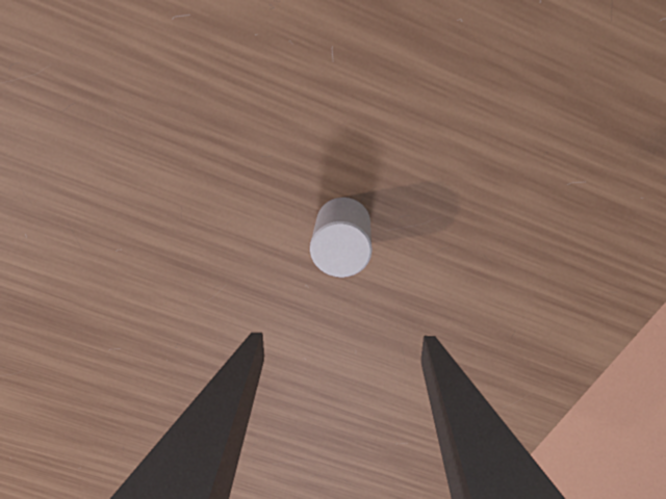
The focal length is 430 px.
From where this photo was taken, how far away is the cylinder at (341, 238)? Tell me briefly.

The cylinder at (341, 238) sits 0.207m from the camera.

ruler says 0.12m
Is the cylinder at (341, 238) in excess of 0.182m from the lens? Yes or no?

No

